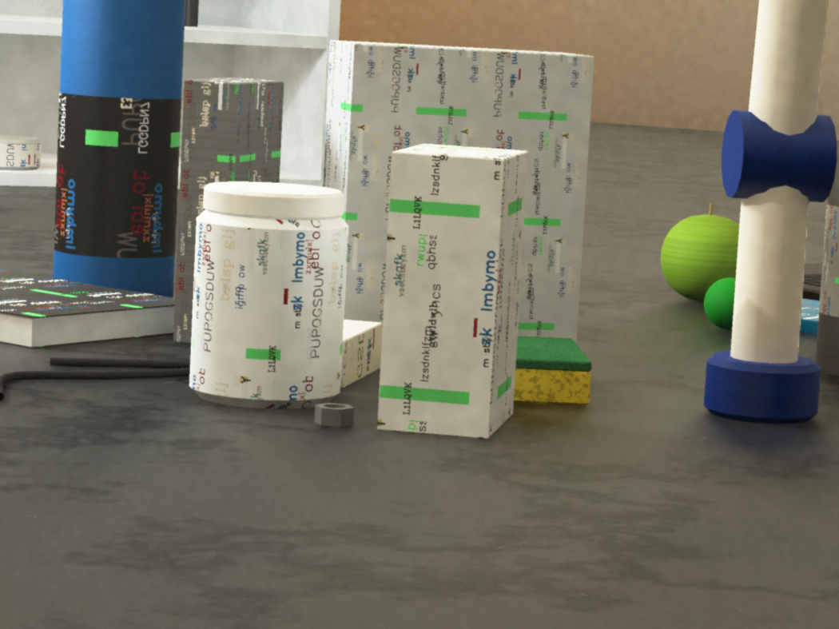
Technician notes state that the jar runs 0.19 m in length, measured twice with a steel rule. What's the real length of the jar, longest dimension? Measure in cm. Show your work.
True span = 19.0 cm, as given
So the length is 19.0 cm.
